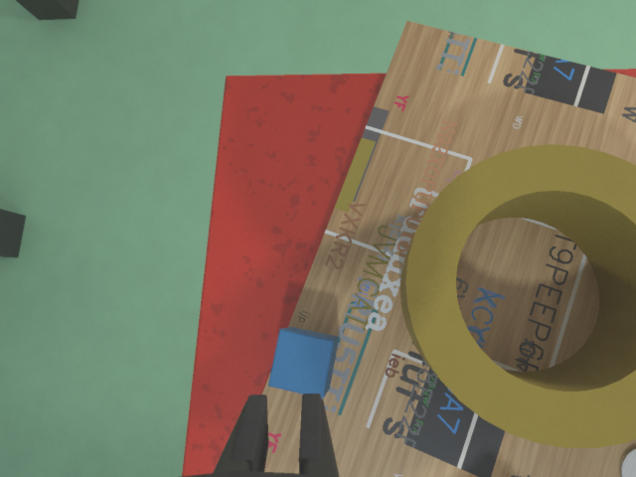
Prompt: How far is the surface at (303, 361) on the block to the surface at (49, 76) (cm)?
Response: approximately 164.5 cm

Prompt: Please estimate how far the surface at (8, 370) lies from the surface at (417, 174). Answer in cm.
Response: approximately 148.7 cm

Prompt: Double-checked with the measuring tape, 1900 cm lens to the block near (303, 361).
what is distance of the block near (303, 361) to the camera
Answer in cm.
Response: That 1900 cm doesn't fit this picture. I'd estimate 18.2 cm.

